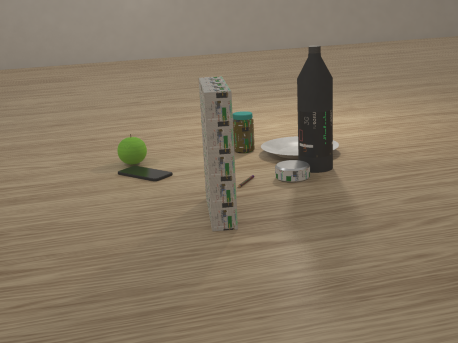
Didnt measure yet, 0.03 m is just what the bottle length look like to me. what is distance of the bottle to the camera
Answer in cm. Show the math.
Real size ≈ 31.3 cm
Edges: (314, 45), (314, 172)
Size in the image = 172 - 45 = 127 px
Focal length ≈ 630 px
Depth = focal length × real size / size in the image = 630 × 31.3 / 127 = 155.3 cm
